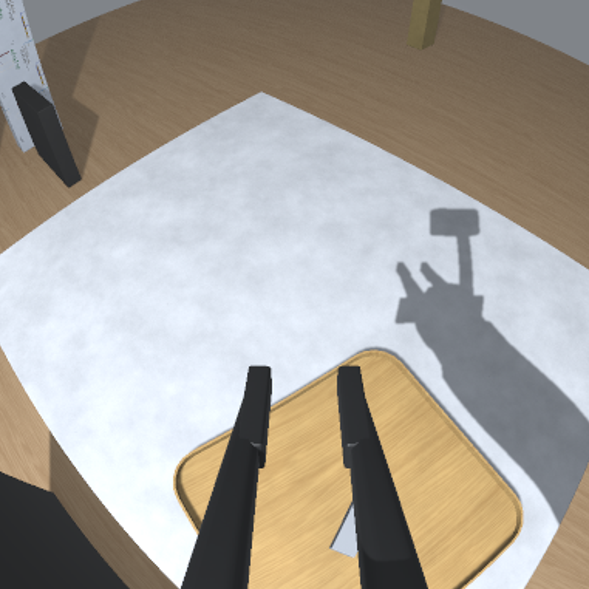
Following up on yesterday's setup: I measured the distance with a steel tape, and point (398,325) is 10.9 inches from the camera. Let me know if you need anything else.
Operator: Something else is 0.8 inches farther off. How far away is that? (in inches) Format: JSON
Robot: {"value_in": 11.7}
